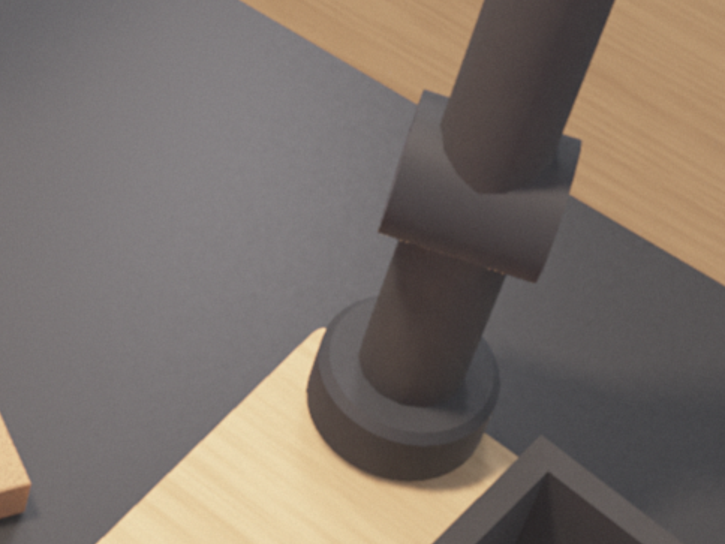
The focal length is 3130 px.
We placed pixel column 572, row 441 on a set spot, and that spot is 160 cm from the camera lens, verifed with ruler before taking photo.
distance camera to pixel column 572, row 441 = 160 cm
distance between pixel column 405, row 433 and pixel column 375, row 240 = 16 cm
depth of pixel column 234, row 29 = 173 cm
